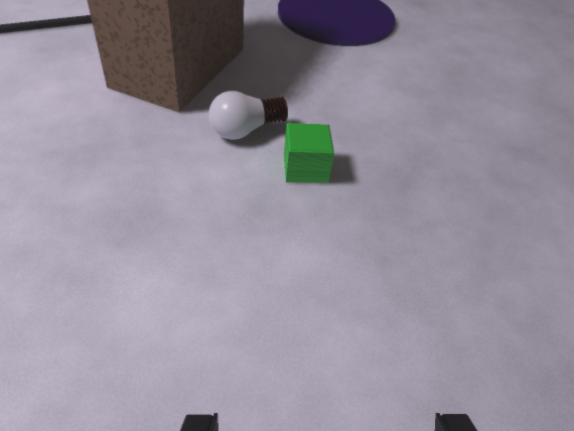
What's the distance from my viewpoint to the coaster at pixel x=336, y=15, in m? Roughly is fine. 0.38 m.
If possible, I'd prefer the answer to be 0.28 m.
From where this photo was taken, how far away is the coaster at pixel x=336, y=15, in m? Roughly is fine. Looks like 0.38 m.
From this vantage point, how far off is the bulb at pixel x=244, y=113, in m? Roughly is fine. It's 0.25 m away.
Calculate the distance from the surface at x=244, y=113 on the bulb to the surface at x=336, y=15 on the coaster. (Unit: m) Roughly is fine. My estimate is 0.17 m.
